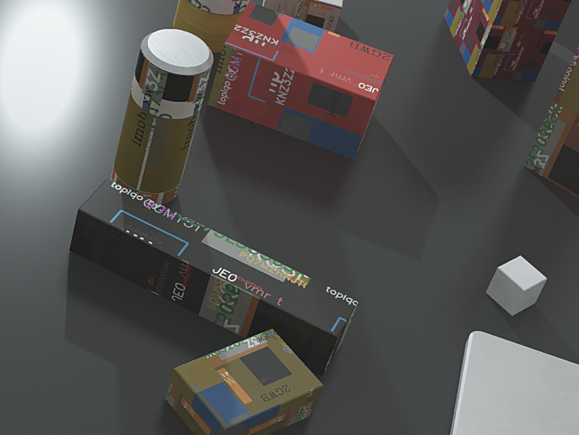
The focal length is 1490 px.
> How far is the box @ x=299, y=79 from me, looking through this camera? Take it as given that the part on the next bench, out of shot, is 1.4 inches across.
It's 47.8 inches away.
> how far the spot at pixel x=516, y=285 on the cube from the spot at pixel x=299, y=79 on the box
Looks like 9.7 inches.
